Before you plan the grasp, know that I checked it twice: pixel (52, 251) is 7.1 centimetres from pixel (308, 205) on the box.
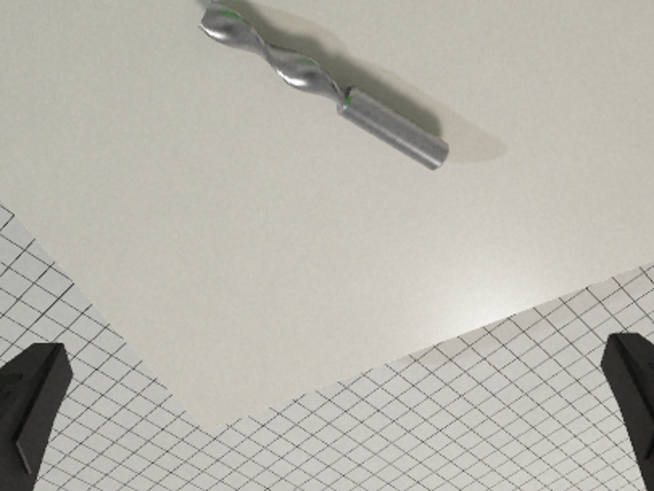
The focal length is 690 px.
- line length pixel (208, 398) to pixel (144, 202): 7.4 centimetres.
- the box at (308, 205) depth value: 18.6 centimetres.
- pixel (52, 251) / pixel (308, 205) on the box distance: 7.1 centimetres.
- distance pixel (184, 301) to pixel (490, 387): 14.4 centimetres.
